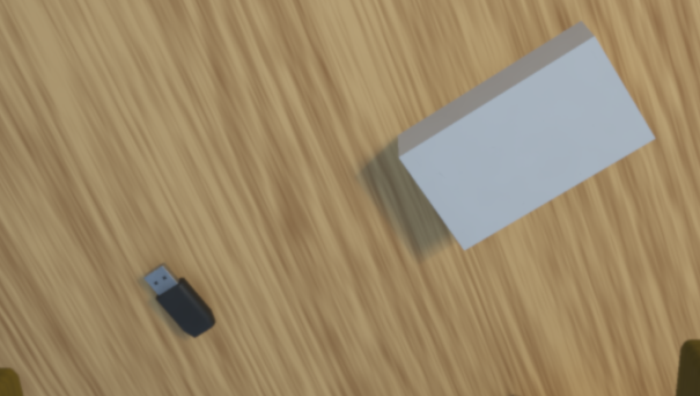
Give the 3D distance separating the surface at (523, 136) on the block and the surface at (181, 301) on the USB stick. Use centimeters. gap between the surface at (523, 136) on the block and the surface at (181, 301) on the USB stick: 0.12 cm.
0.12 cm can't be right. It looks like about 18.7 cm.

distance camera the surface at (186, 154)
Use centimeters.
~45.9 cm

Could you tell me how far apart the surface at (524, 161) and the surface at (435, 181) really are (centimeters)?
~4 cm

